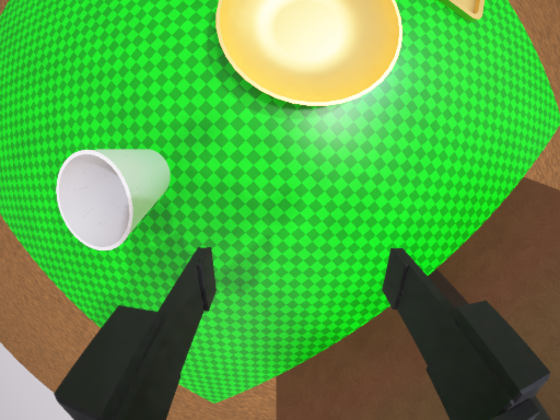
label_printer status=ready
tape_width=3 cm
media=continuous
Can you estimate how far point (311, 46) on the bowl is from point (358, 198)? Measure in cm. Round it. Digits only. 16
